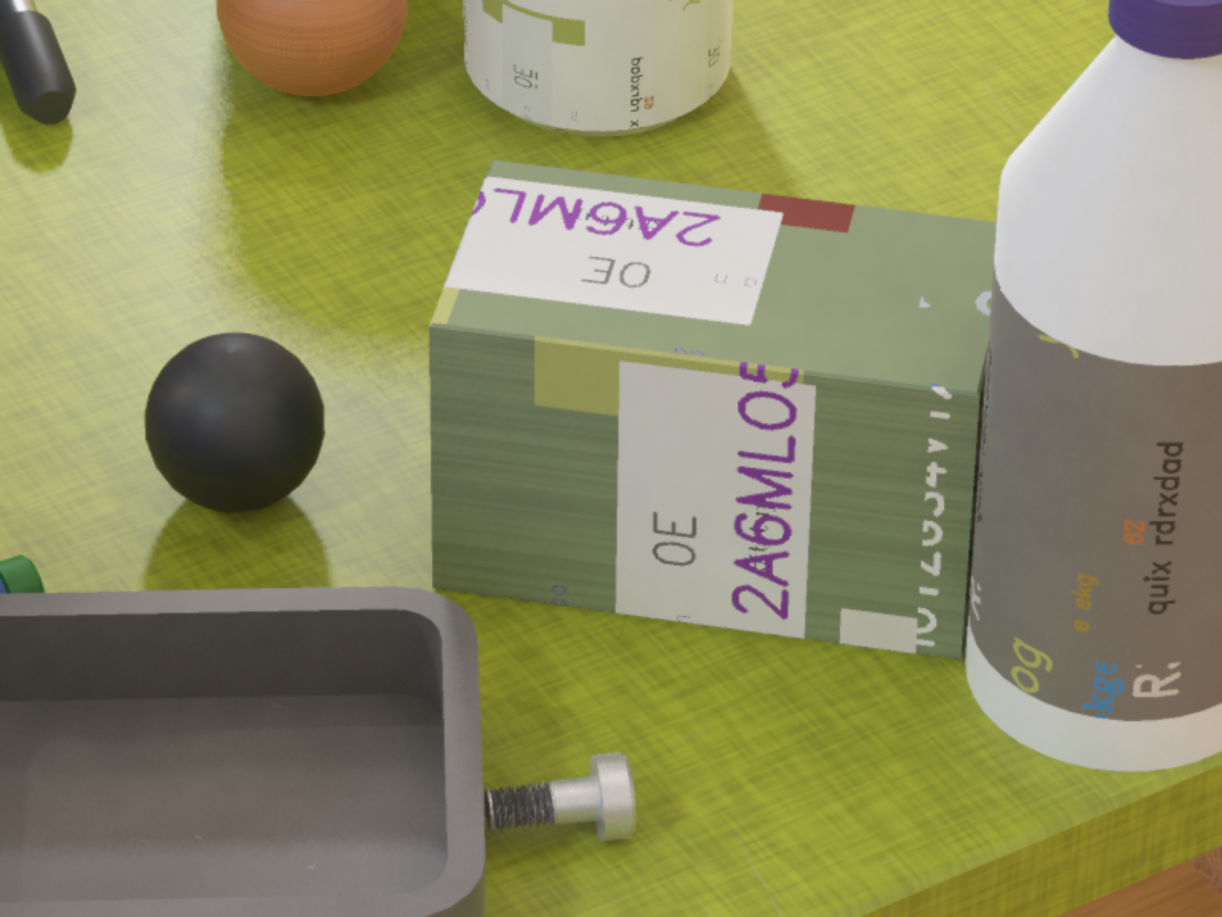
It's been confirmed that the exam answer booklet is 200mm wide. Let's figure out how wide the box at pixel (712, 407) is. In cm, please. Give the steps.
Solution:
Distance ≈ 113.5 cm
Edge pixels: (430, 373), (980, 441)
Span in the image = sqrt((980 - 430)^2 + (441 - 373)^2) = 554 px
Focal length ≈ 5060 px
Actual span = distance * span in the image / focal length = 113.5 * 554 / 5060 = 12.4 cm
